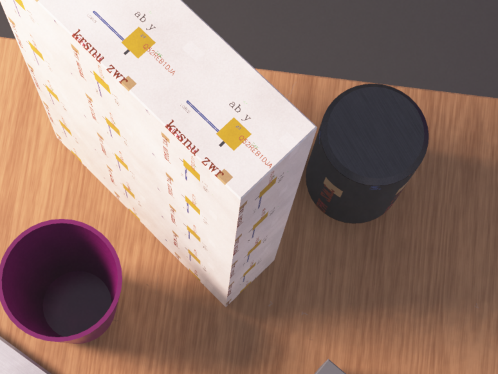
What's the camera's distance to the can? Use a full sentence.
The distance from the camera to the can is 27 in.
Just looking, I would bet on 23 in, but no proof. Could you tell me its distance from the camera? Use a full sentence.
The distance between the lens and the can is 27 in.
